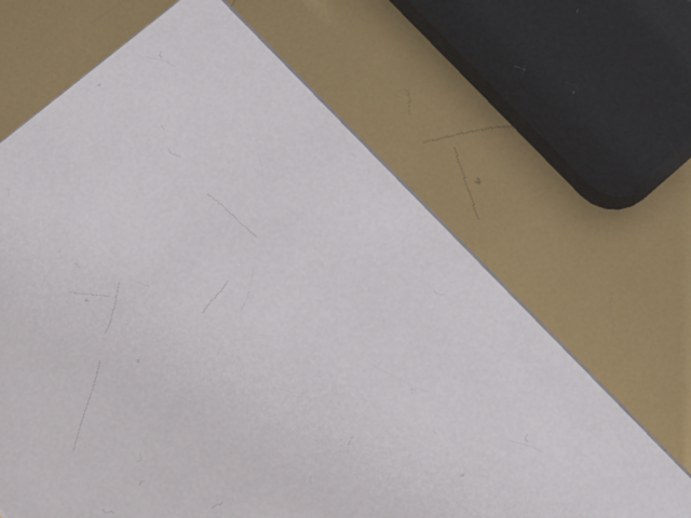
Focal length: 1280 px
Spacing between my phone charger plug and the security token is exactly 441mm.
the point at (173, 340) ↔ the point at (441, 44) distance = 102mm
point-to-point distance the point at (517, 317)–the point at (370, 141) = 79mm
